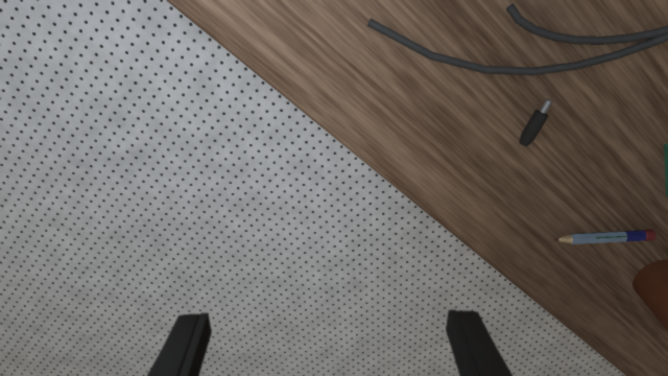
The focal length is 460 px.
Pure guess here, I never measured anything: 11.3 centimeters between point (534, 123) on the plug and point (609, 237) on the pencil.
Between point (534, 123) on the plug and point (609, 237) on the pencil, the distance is 14.1 centimeters.
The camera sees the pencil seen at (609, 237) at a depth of 40.5 centimeters.
